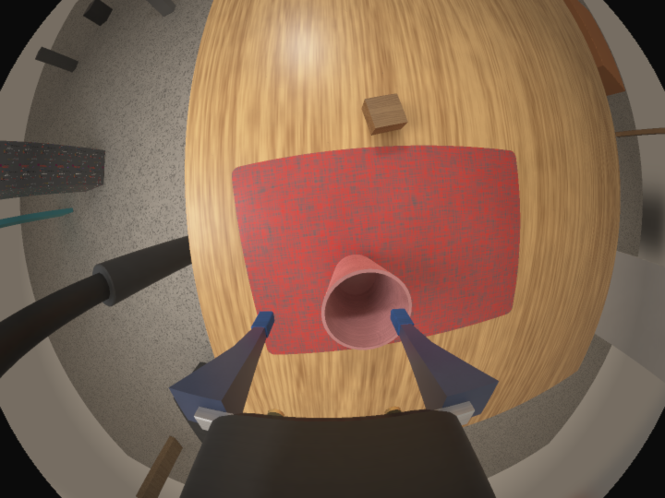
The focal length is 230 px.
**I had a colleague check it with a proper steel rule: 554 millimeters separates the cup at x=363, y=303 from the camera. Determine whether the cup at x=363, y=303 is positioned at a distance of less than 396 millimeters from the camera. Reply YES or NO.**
NO.

